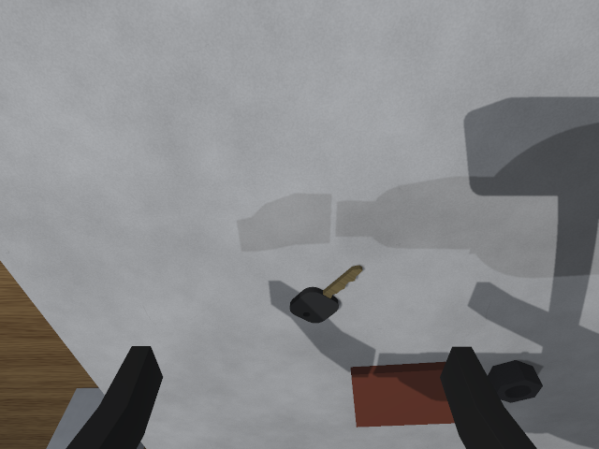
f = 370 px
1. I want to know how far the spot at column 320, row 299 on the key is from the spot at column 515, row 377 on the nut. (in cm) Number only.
13.8
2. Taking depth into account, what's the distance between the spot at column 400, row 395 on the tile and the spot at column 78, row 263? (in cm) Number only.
21.9
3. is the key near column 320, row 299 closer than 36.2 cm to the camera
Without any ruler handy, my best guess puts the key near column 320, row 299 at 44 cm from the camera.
Yes
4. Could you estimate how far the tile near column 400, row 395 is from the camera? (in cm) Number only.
25.4
